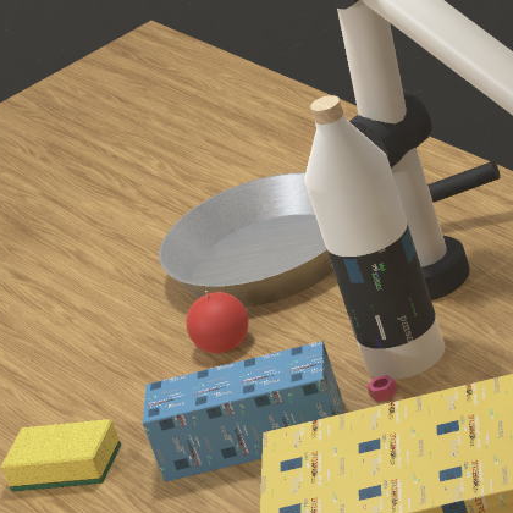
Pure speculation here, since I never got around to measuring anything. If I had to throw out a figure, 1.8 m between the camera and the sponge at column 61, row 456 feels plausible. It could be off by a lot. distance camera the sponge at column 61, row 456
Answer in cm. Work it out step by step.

Real size ≈ 11.9 cm
Endpoints: (4, 461), (117, 450)
Size in the image = sqrt((117 - 4)^2 + (461 - 450)^2) = 114 px
Focal length ≈ 2830 px
Distance from the camera = focal length * real size / size in the image = 2830 * 11.9 / 114 = 295.4 cm
